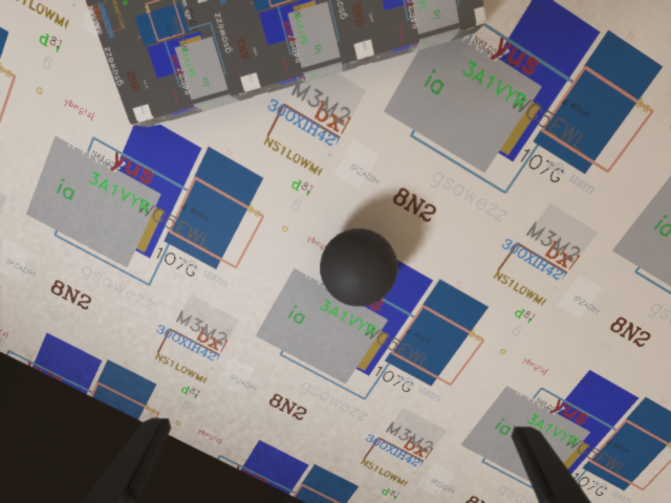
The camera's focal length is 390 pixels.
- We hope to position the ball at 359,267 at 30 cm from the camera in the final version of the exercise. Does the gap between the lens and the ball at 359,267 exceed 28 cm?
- no
